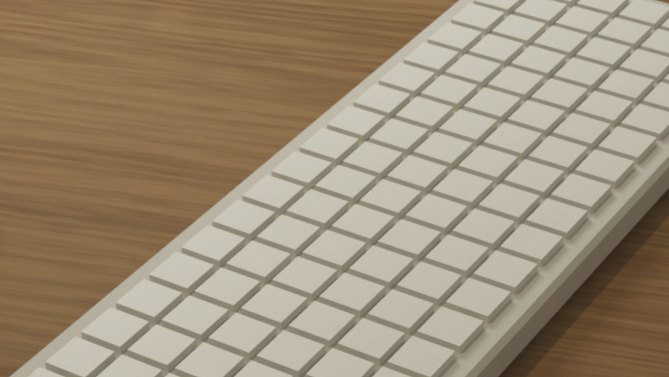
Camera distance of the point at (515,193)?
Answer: Roughly 790 mm from the viewpoint.
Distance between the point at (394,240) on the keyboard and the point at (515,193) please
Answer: My estimate is 53 mm.
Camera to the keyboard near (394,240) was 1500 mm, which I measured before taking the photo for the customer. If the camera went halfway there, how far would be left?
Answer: That would be 750 mm.
